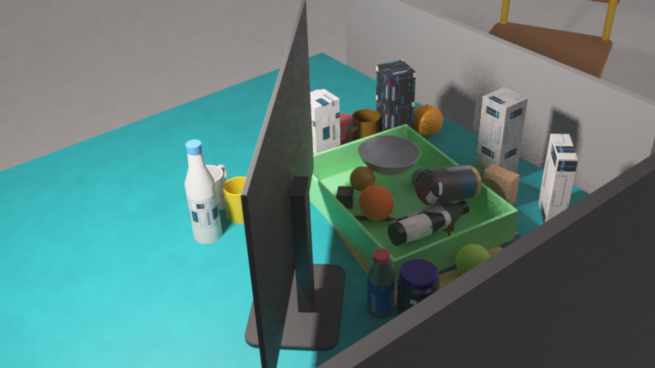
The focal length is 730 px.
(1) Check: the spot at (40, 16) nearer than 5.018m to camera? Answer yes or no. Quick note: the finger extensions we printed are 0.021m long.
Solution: Yes
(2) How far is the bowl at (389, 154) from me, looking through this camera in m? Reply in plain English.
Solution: The camera sees the bowl at (389, 154) at a depth of 1.685m.
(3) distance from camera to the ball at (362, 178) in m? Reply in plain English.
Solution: The camera is separated from the ball at (362, 178) by 1.578m.
